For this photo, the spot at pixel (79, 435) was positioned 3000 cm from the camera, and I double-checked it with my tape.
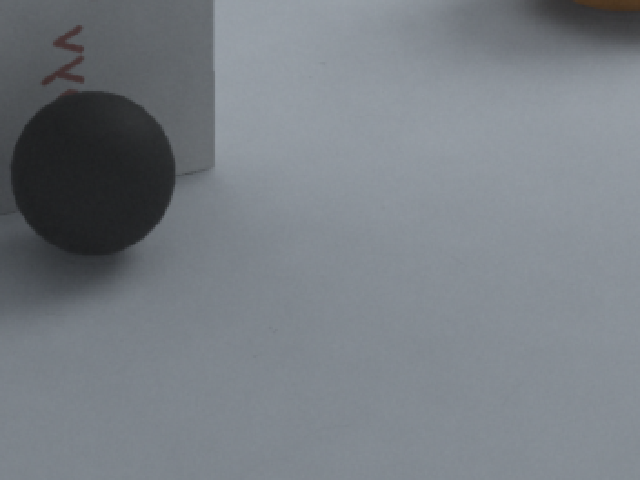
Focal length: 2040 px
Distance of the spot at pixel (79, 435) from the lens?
3000 cm can't be right. It looks like about 41.7 cm.
